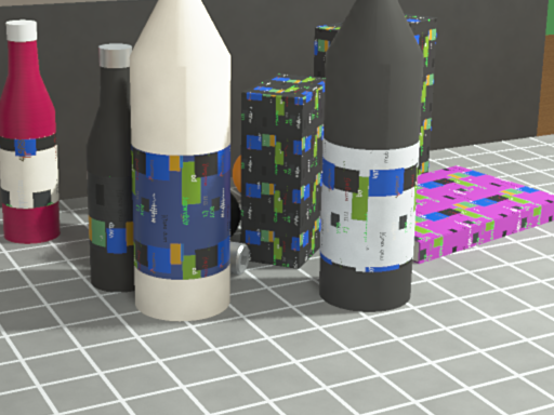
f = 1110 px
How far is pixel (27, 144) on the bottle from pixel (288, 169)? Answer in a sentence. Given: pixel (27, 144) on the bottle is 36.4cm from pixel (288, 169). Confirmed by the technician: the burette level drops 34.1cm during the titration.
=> The stated value is 36.4cm.
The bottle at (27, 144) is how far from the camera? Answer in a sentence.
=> It's 152cm away.
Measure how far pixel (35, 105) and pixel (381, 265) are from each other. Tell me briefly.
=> 53cm
